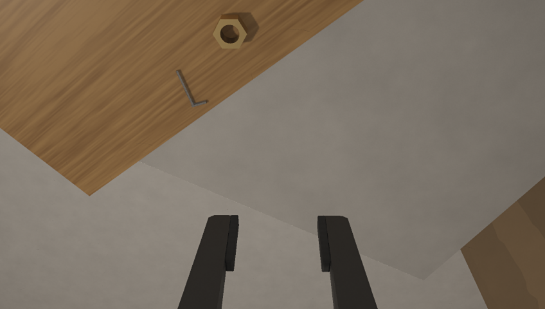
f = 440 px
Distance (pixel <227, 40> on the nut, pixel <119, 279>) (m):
1.411
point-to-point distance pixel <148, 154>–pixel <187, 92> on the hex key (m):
0.092
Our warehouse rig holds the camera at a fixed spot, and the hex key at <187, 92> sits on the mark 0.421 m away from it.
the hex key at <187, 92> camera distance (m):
0.421
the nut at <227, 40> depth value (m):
0.386
